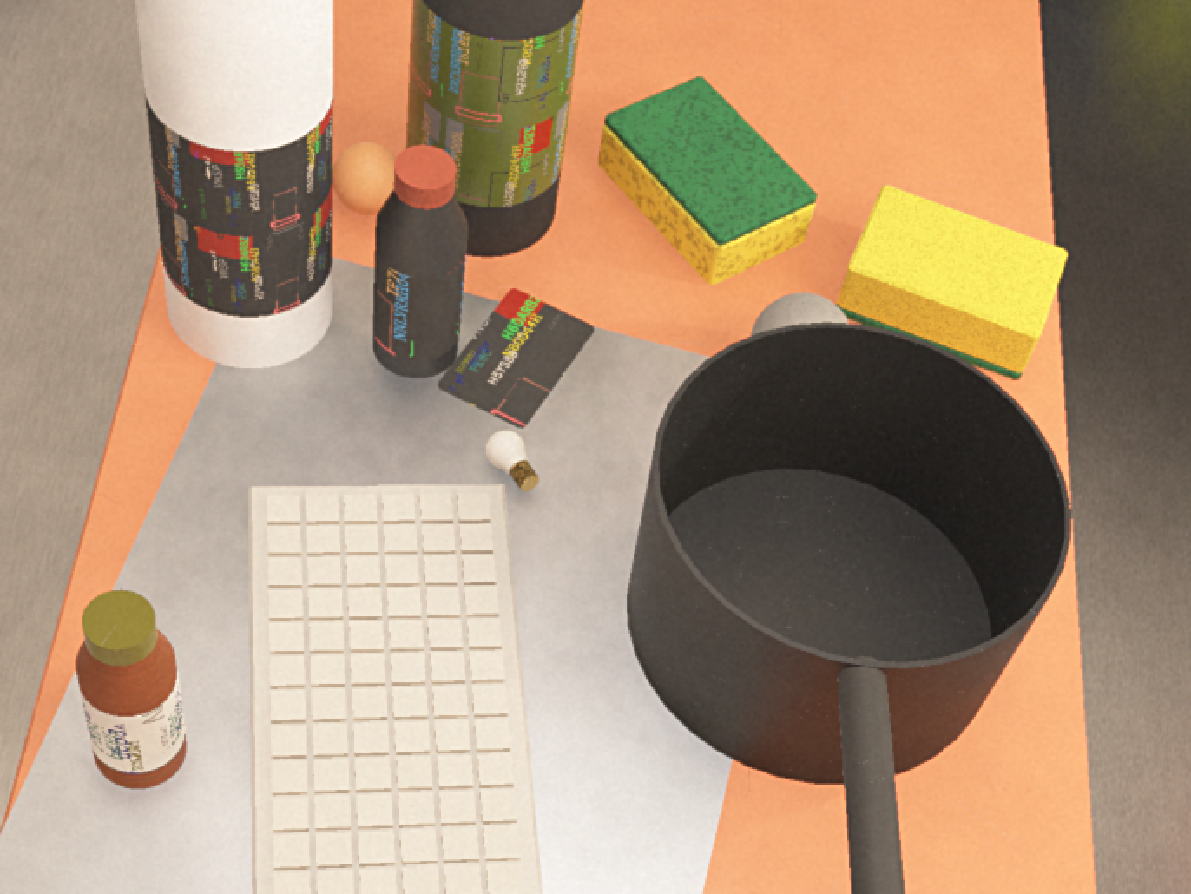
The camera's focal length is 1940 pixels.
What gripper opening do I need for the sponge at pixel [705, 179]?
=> Roughly 81 mm.
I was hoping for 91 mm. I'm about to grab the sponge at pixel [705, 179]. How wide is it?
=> Roughly 81 mm.
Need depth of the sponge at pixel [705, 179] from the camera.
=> Roughly 1105 mm.
